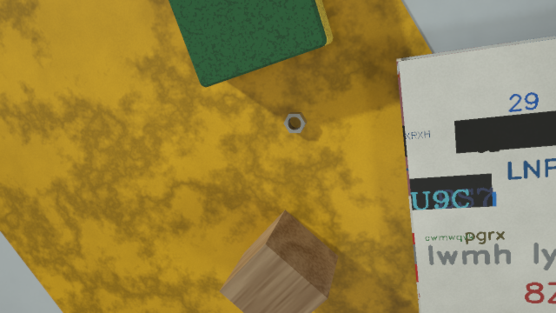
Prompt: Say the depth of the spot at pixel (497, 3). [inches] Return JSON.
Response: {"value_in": 7.2}

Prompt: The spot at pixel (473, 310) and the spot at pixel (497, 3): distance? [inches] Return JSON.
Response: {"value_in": 5.6}

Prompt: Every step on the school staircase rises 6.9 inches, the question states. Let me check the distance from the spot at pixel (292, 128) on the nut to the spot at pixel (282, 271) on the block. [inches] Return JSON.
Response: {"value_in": 2.8}

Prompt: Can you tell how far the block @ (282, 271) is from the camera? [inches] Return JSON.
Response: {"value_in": 8}

